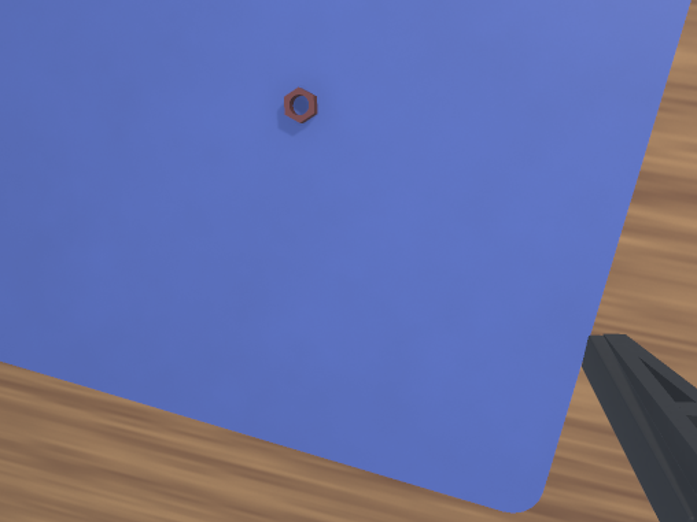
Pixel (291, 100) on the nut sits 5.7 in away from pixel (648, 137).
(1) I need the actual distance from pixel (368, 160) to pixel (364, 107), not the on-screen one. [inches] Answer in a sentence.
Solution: I get 0.9 in.
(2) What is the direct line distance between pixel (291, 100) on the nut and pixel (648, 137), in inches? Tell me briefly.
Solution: Straight line: 5.7 in.
